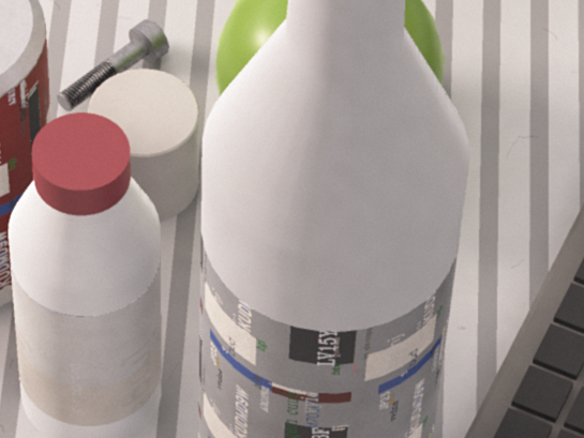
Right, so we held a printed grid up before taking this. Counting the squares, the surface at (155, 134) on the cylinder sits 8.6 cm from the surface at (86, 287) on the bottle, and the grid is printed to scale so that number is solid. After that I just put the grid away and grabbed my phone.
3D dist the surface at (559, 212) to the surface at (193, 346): 10.5 cm
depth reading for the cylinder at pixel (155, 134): 73.2 cm
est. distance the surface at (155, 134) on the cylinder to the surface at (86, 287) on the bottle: 8.6 cm
